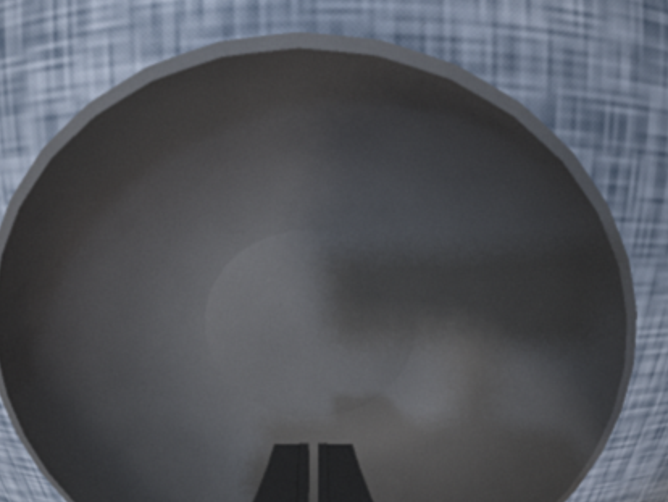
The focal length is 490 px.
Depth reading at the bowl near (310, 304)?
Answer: 5.9 in.
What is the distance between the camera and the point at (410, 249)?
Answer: 5.6 in.
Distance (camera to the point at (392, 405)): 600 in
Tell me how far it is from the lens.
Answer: I think there's been a mix-up: it looks like 6.4 in, not 600 in.
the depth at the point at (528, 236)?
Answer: 4.8 in.
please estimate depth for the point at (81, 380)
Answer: 5.3 in.
